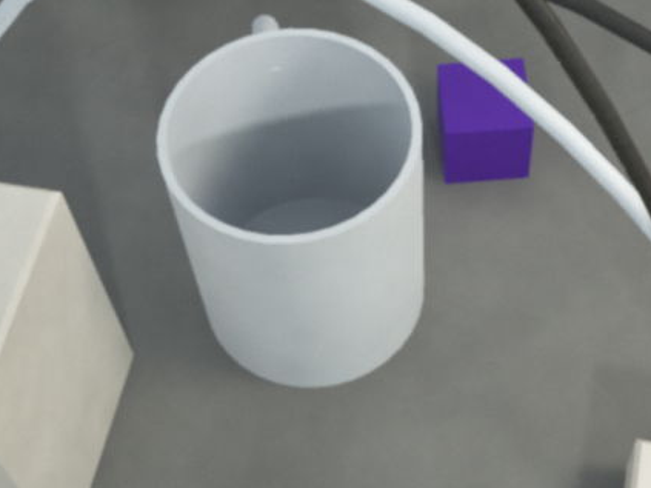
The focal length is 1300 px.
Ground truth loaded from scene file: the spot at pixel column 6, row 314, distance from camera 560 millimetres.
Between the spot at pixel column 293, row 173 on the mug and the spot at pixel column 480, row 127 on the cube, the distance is 111 millimetres.
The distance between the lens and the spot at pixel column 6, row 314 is 560 millimetres.
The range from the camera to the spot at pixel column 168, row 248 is 771 millimetres.
